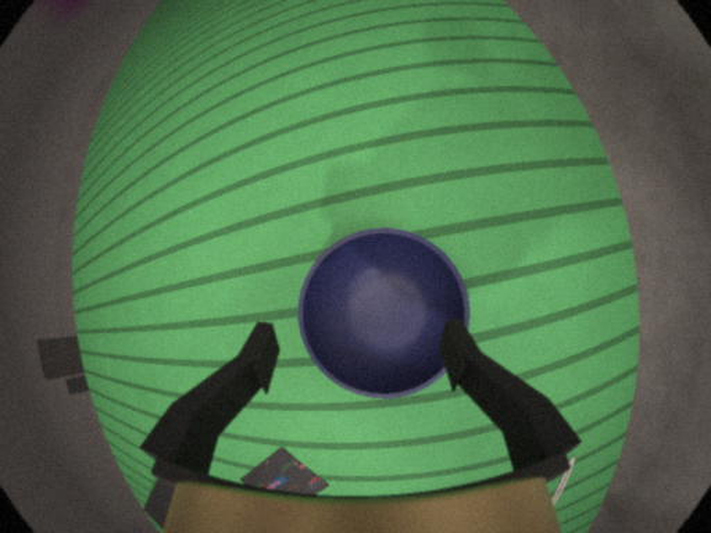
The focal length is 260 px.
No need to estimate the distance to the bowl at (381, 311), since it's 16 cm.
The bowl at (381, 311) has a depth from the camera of 16 cm.
